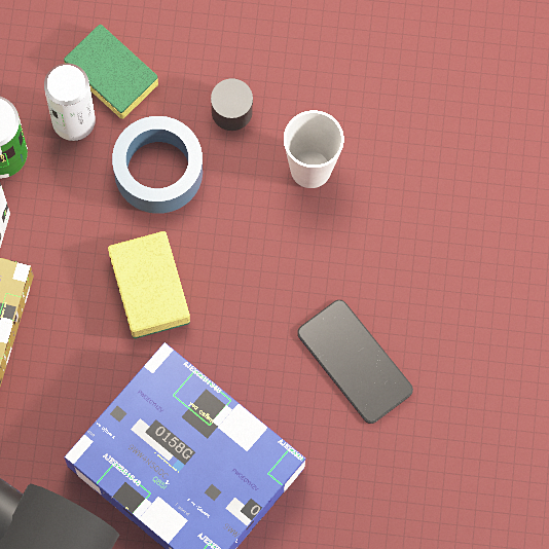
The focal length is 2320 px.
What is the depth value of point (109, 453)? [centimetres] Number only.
268
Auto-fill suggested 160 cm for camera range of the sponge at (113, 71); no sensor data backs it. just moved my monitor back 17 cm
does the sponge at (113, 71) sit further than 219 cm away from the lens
yes
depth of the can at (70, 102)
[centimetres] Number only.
273
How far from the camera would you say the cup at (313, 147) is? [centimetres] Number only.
284
